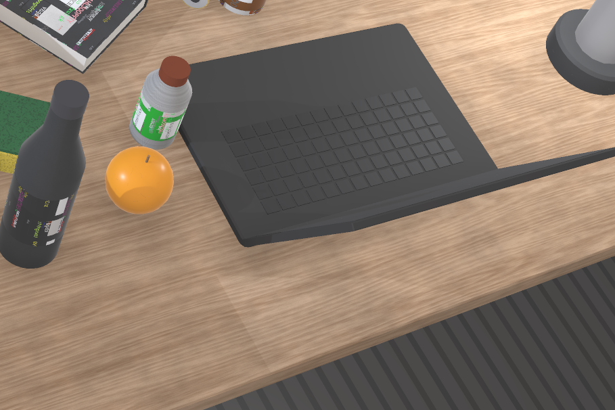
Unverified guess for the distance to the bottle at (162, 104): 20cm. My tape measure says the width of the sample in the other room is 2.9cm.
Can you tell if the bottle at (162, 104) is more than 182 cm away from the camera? no
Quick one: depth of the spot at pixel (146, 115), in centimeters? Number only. 143
